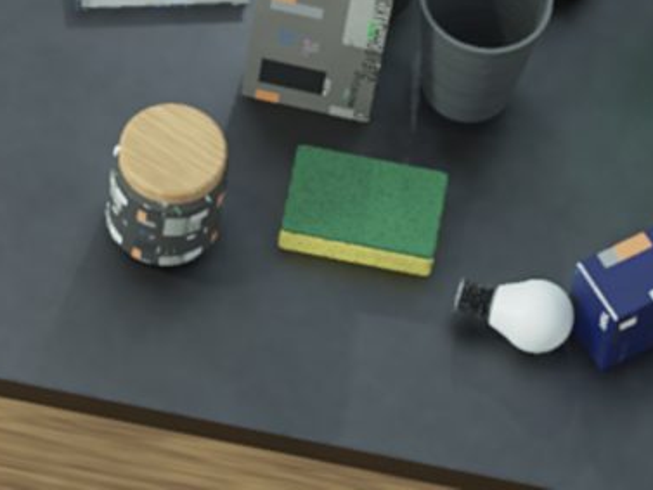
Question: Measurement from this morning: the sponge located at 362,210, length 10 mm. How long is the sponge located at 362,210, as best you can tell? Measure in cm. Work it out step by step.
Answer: 10 mm can't be right, so I'll go by the picture.
Distance from the camera ≈ 413.7 cm
Opposite edges: (287, 195), (439, 224)
Size in the image = √((439 - 287)² + (224 - 195)²) = 155 px
Focal length ≈ 6080 px
Real size = distance from the camera × size in the image / focal length = 413.7 × 155 / 6080 = 10.5 cm
